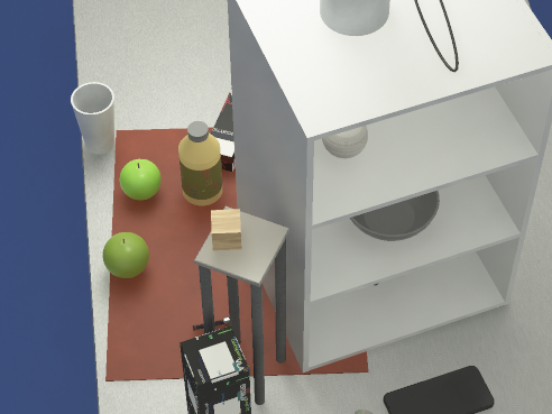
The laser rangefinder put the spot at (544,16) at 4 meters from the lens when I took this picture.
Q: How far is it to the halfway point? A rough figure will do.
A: 2 meters
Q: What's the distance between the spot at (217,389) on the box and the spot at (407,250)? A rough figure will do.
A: Approx. 0.4 meters
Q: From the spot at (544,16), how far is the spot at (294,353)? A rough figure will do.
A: Approx. 1.9 meters
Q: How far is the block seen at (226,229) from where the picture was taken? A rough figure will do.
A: Approx. 2 meters
